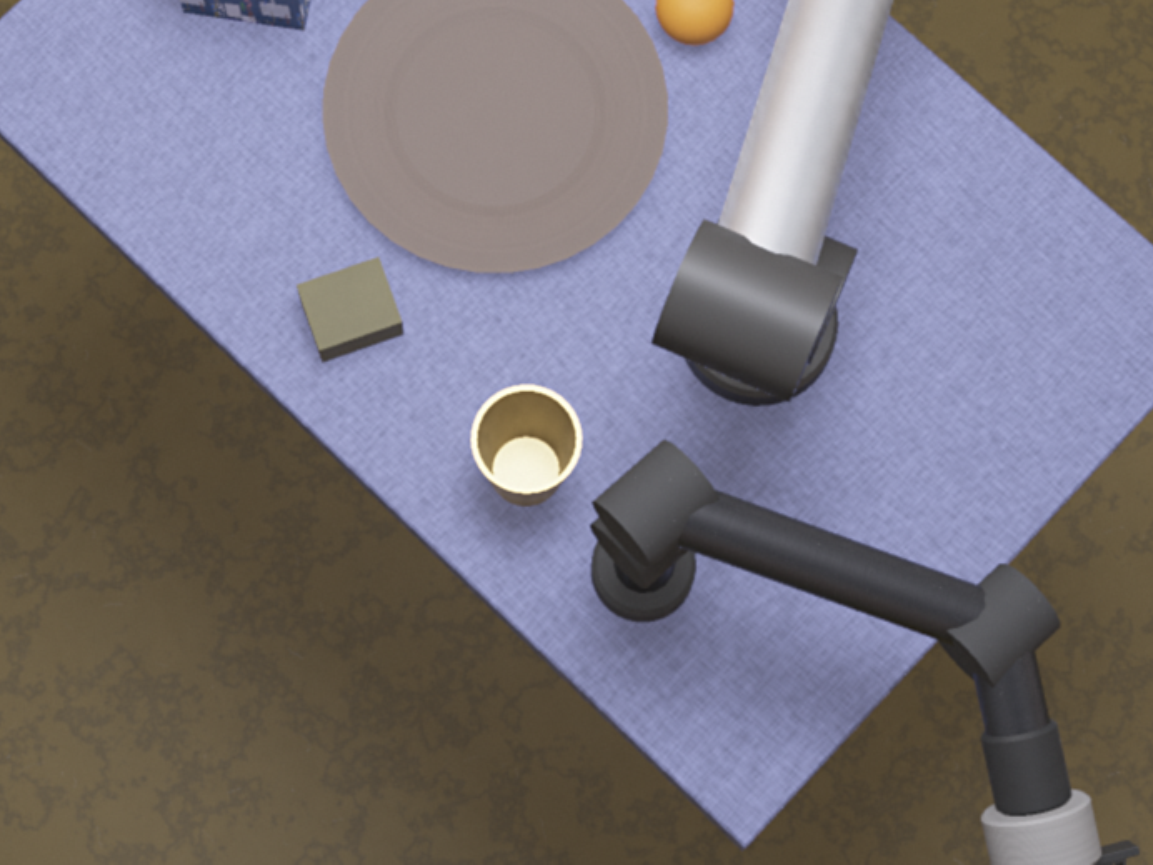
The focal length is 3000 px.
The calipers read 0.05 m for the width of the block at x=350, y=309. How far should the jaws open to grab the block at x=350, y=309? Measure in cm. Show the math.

True span ≈ 5.0 cm (given)
So the width is 5.0 cm.
